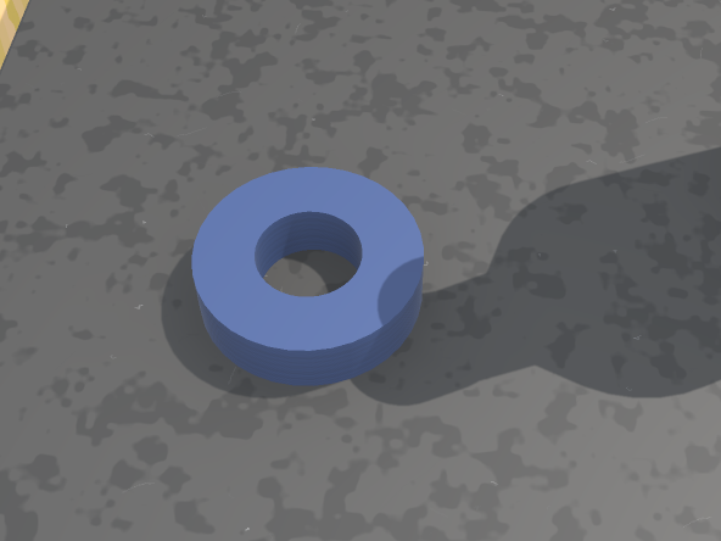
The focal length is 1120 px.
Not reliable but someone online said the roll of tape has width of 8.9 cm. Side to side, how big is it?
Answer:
Width-wise, the roll of tape comes in at 6.7 cm.
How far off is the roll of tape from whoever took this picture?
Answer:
The depth of the roll of tape is 31.7 cm.
